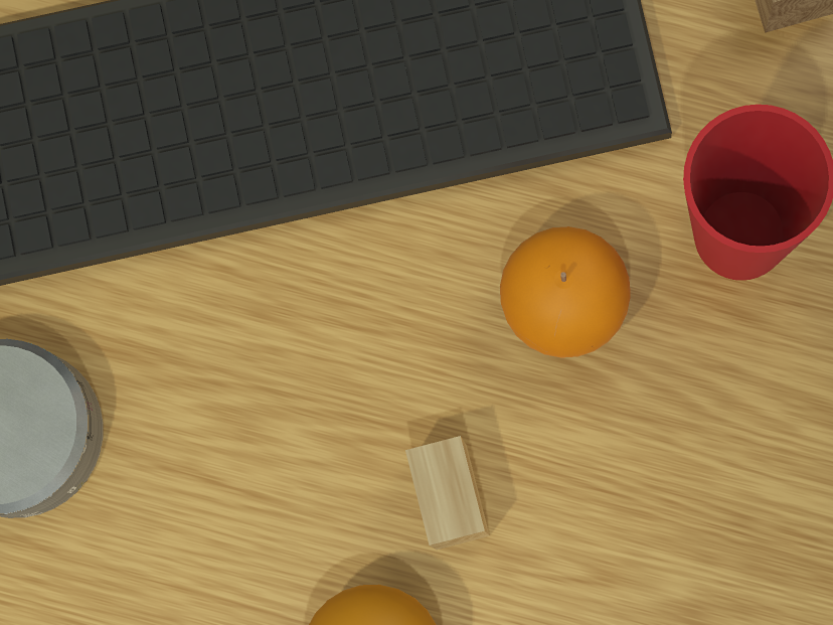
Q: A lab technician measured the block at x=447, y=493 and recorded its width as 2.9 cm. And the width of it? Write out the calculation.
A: Actual size = 2.9 cm (your figure)
There's nothing to calculate: the width is 2.9 cm.
